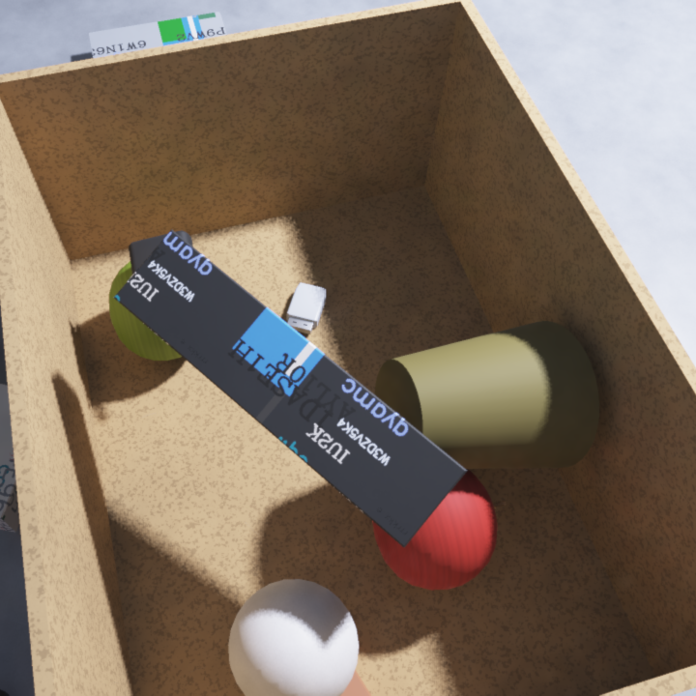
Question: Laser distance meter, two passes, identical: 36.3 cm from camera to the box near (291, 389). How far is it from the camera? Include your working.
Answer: Depth = 36.3 cm (your figure)
Answer: 36.3 cm
